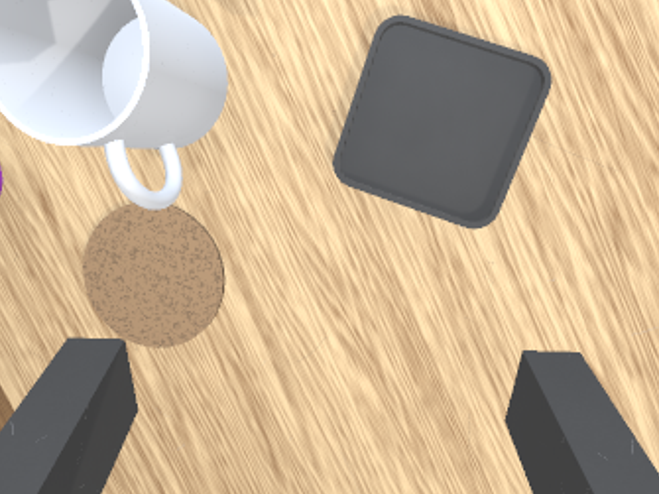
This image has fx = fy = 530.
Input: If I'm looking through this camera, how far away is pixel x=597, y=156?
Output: ~30.7 centimetres
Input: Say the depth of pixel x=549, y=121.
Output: ~30.8 centimetres
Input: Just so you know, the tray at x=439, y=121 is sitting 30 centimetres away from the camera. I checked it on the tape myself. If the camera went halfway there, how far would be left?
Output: 15 centimetres
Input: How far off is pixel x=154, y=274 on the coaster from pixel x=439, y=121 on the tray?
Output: ~20.2 centimetres
